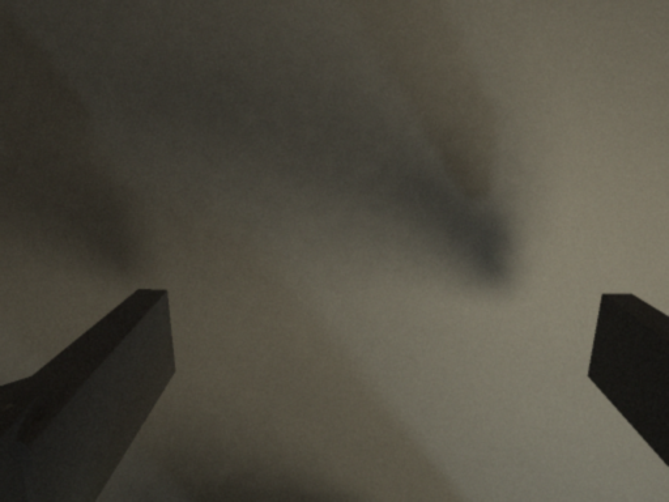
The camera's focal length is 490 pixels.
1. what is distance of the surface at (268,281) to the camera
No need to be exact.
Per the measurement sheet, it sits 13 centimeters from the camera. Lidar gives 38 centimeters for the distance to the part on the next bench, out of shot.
13 centimeters
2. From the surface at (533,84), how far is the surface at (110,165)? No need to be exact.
approximately 10 centimeters
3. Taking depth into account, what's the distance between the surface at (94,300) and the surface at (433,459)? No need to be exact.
approximately 11 centimeters
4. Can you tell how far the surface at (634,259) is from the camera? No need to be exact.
approximately 12 centimeters
